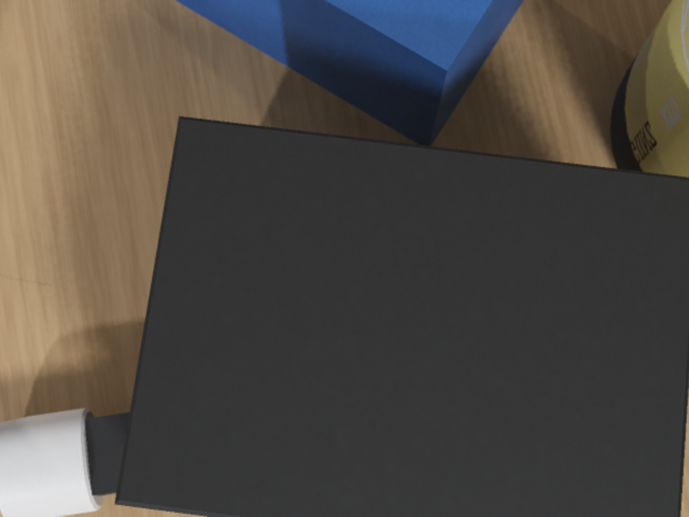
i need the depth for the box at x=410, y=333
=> 189 millimeters
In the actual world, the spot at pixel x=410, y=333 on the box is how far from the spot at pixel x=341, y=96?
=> 94 millimeters
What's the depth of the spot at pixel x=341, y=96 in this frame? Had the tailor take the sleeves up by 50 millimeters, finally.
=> 267 millimeters
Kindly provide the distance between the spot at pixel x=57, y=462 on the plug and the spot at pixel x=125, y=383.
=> 28 millimeters
